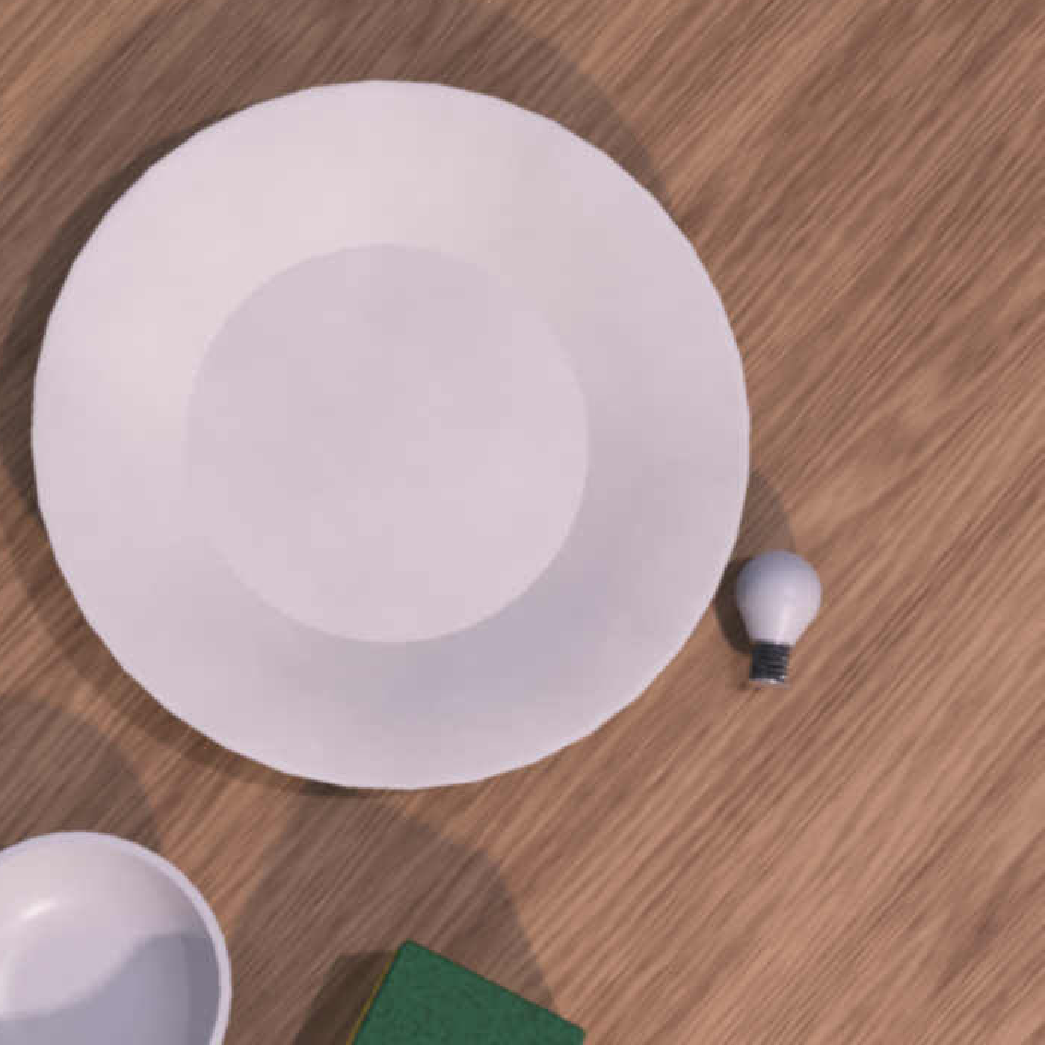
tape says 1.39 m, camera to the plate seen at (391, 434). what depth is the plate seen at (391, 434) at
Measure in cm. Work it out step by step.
Distance from the camera = 139.0 cm (from the question)
No estimate is needed, so the answer is 139.0 cm.
